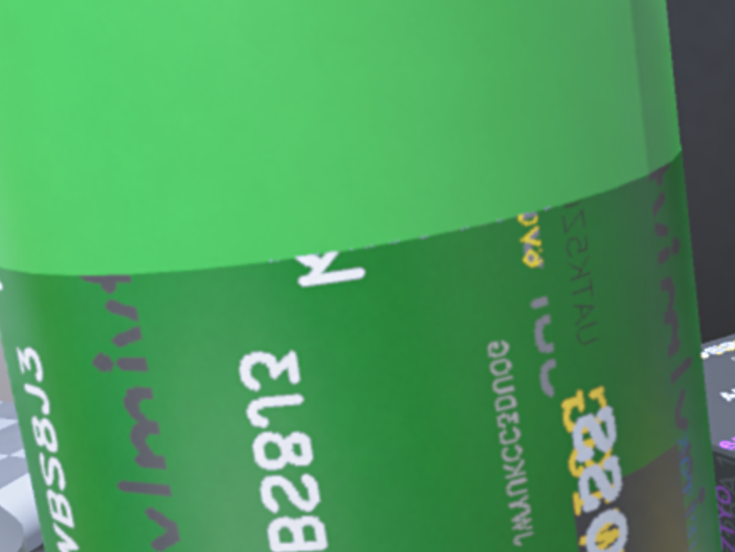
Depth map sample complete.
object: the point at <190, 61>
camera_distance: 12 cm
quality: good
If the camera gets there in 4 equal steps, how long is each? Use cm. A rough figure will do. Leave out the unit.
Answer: 3
